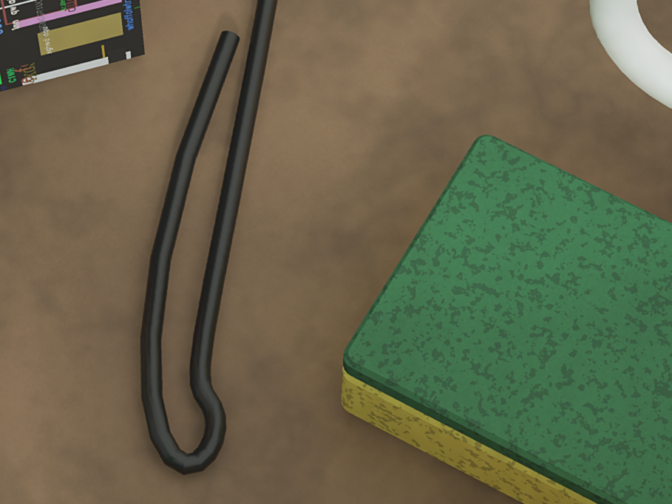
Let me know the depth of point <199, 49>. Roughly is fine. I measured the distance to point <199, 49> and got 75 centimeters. 75 centimeters
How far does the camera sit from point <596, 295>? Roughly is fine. About 68 centimeters
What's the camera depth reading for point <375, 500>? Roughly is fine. About 69 centimeters
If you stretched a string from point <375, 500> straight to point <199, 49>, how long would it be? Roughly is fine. About 15 centimeters
